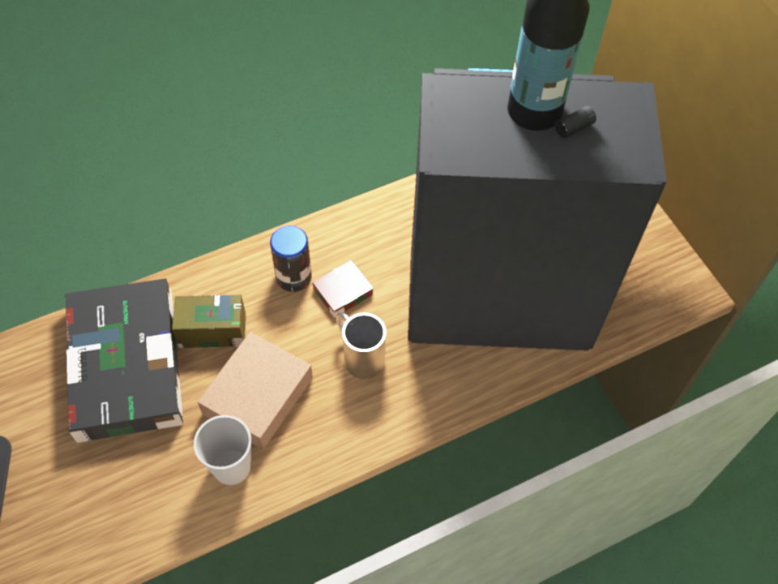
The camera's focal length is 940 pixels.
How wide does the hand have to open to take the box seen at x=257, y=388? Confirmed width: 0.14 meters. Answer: 0.14 meters
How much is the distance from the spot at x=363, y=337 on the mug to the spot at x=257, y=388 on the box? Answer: 0.22 meters
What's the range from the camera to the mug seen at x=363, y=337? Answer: 1.73 meters
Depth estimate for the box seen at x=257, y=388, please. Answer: 1.65 meters
